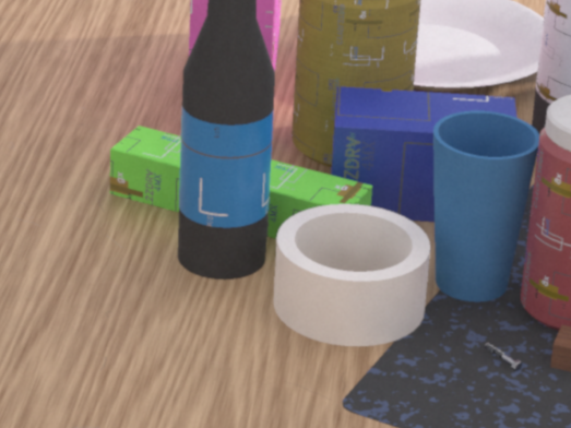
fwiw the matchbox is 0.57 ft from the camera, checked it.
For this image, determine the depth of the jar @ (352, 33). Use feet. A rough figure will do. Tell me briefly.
Looks like 5 ft.
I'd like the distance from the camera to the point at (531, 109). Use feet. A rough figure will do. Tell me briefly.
Around 5 ft.
